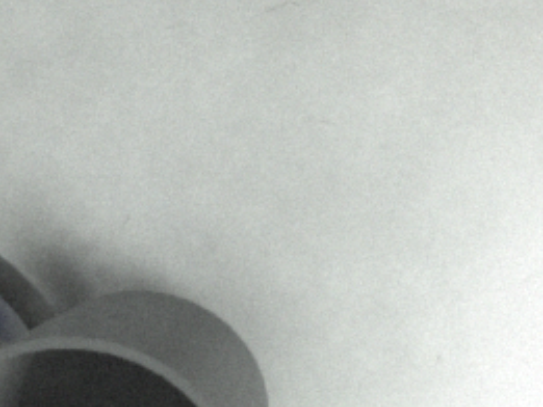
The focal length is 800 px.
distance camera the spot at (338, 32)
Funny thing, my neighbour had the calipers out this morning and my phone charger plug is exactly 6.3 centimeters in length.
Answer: ~28.4 centimeters
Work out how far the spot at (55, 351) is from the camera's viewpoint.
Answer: ~29.4 centimeters
